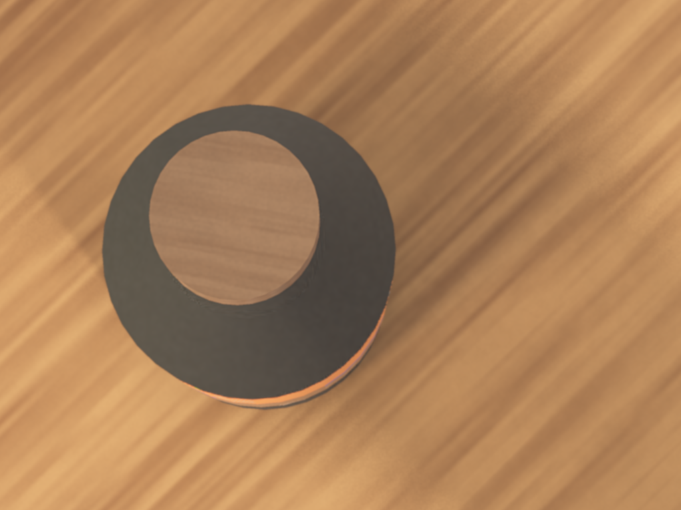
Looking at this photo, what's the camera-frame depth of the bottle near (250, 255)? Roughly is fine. Depth: 0.59 m.
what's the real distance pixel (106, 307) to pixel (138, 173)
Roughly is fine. Looks like 0.15 m.
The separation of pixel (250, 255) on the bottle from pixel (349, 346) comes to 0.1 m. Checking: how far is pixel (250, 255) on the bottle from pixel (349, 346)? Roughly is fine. You said it's 0.1 m.
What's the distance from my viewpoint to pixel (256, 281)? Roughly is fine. The camera is 0.64 m from pixel (256, 281).
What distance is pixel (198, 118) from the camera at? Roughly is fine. The camera is 0.74 m from pixel (198, 118).
